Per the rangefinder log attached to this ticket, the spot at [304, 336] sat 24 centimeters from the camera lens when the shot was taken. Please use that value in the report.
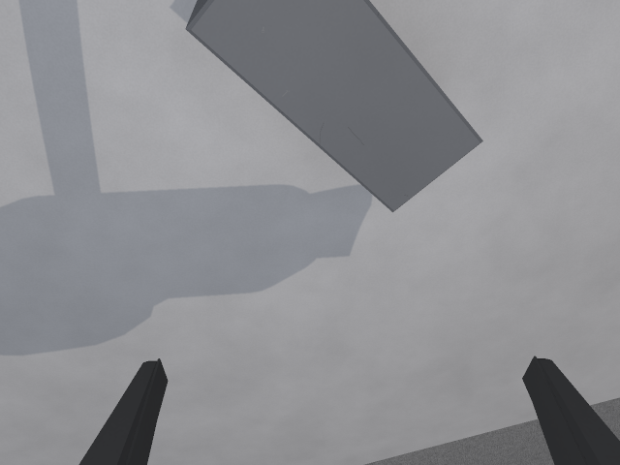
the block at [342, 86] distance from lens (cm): 11.6
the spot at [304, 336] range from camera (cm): 24
